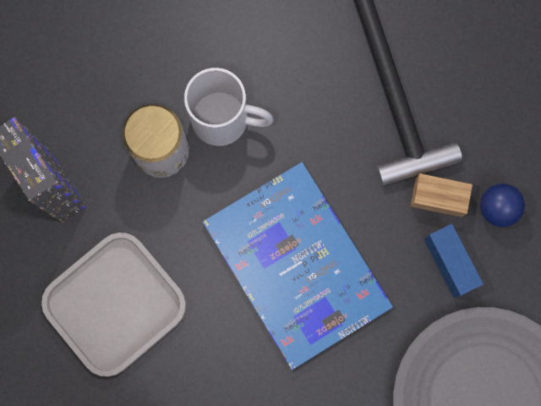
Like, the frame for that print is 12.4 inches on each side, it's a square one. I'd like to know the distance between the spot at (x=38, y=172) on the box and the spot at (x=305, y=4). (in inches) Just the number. 17.8
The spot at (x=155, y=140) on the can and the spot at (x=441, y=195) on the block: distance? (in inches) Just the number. 14.8
